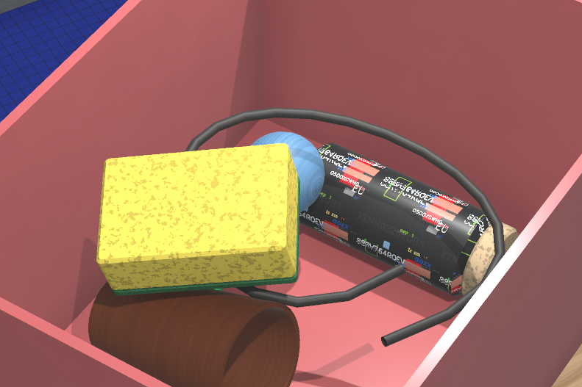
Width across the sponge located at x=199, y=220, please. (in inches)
3 inches
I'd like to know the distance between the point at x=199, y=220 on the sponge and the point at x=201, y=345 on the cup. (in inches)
3 inches
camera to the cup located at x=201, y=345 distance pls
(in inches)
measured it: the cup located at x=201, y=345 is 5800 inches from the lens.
About 44 inches, going by the photo. Is 5800 inches a typo?
